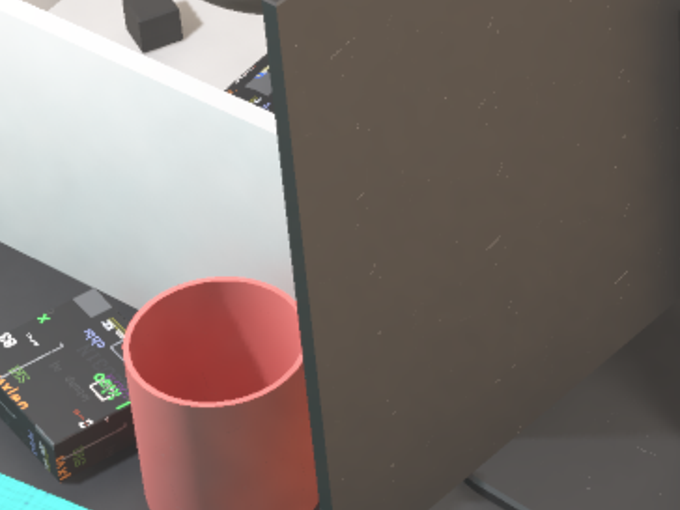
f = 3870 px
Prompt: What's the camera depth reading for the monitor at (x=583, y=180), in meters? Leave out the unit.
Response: 1.7

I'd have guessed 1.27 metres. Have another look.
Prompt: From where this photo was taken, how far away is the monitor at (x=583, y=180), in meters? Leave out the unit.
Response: 1.7

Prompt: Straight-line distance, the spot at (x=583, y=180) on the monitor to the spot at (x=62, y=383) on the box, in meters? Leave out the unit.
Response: 0.34

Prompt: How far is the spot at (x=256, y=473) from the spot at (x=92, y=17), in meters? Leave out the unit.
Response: 0.42

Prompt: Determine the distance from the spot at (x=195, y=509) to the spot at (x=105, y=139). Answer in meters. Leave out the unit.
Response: 0.2

